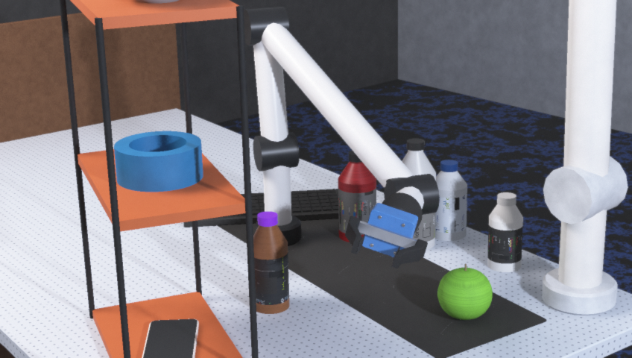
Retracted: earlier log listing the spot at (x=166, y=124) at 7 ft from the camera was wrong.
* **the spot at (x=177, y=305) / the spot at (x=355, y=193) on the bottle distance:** 1.3 ft
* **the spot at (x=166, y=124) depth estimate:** 8.7 ft
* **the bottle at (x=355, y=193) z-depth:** 6.2 ft
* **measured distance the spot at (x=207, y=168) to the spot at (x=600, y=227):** 1.9 ft
